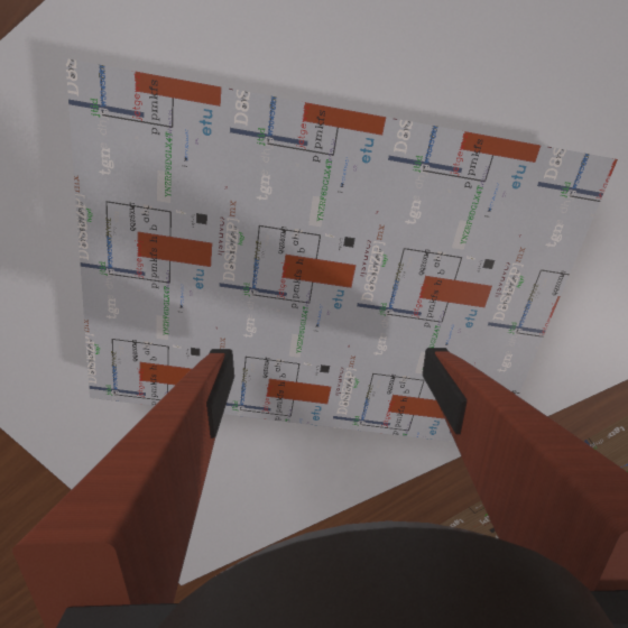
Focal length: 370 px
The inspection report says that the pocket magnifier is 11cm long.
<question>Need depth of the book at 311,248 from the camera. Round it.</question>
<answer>About 16cm.</answer>
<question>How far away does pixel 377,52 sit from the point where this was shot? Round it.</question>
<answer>About 15cm.</answer>
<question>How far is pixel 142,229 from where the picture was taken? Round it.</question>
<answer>About 15cm.</answer>
